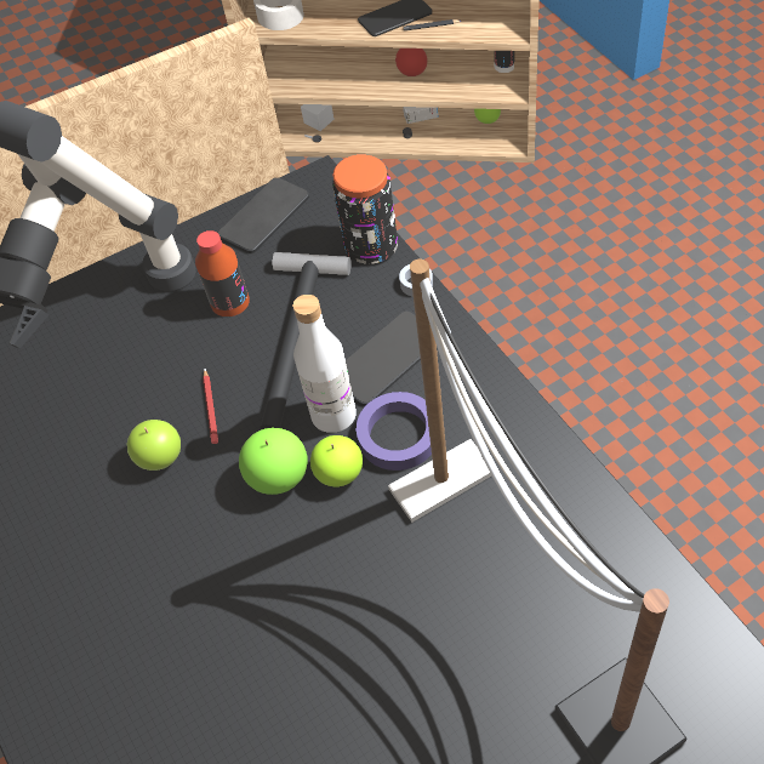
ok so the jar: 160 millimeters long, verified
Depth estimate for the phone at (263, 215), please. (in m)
1.6 m
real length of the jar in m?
0.16 m
